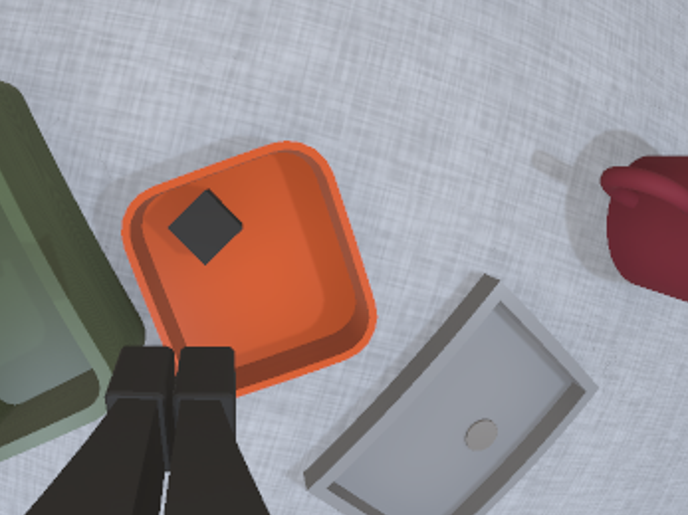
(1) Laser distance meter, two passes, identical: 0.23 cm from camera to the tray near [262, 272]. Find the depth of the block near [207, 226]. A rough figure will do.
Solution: 0.2 m
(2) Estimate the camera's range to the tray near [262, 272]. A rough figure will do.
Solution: Roughly 0.23 m. The 0.23 cm figure must have the wrong number or unit.
